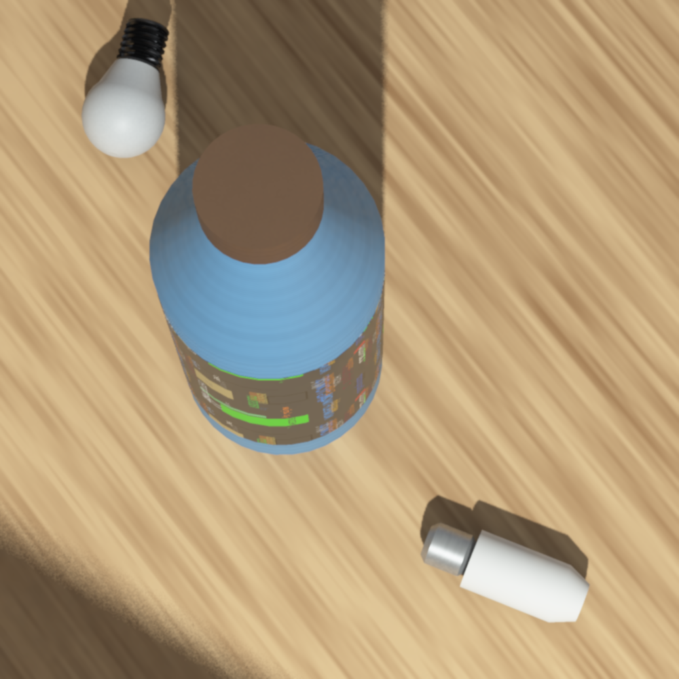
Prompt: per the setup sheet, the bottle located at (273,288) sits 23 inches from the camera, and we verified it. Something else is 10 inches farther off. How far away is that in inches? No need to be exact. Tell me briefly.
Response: That comes to 33 inches.

